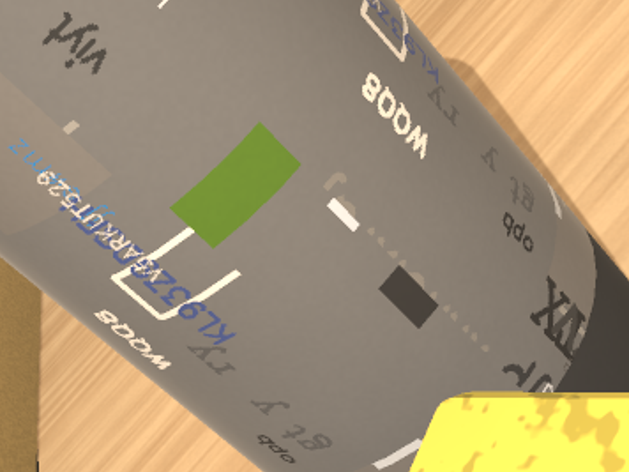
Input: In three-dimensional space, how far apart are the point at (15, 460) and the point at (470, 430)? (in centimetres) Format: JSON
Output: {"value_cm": 15.1}
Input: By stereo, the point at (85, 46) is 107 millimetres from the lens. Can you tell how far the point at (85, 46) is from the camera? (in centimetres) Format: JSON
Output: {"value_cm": 10.7}
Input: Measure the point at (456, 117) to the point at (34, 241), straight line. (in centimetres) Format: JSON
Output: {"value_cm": 4.8}
